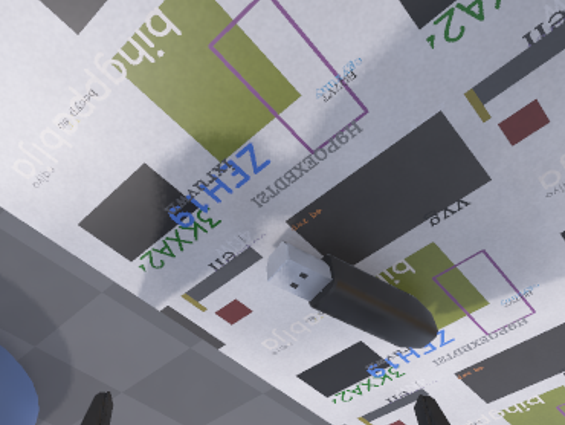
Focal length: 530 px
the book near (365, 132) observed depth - 4 in.
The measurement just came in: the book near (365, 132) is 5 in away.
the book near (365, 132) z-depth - 5 in.
